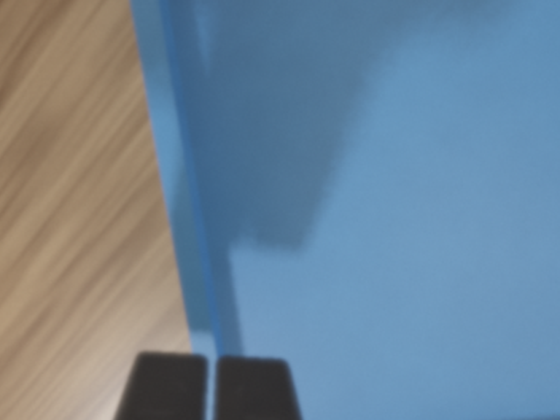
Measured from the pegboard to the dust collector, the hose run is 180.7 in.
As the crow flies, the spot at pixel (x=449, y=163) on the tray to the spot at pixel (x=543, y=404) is 2 in.
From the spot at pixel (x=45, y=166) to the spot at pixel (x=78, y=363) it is 1.6 in.
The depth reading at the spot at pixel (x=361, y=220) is 4.3 in.
